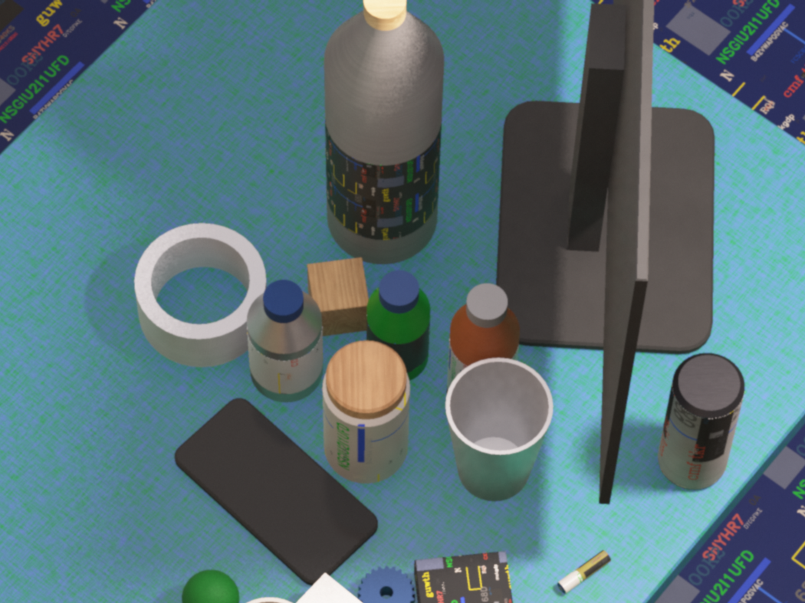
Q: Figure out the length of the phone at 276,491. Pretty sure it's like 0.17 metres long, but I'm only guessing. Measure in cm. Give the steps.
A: Distance: about 238.8 cm
Opposite edges: (204, 424), (349, 557)
Apparent size = sqrt((349 - 204)^2 + (557 - 424)^2) = 197 px
Focal length: about 3160 px
Physical size = distance * apparent size / focal length = 238.8 * 197 / 3160 = 14.9 cm
